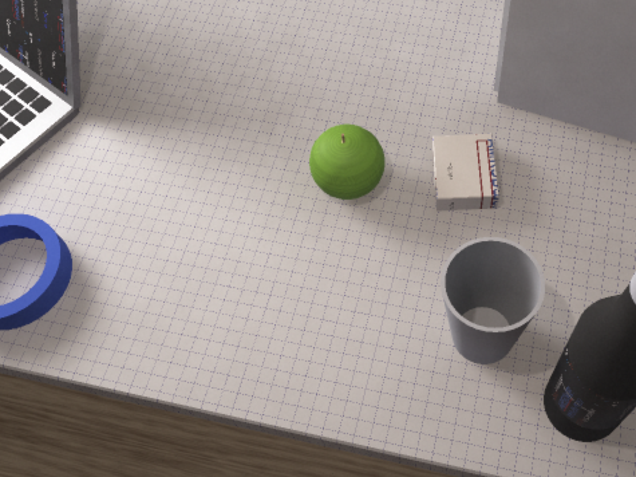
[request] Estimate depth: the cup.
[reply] about 0.592 m
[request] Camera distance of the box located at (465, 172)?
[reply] about 0.65 m
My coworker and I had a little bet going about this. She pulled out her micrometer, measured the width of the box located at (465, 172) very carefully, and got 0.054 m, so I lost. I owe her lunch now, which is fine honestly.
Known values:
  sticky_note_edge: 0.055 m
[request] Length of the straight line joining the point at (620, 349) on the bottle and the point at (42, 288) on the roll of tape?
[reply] about 0.46 m
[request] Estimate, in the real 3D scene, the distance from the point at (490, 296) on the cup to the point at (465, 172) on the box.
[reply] about 0.12 m
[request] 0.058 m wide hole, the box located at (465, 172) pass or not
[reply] yes
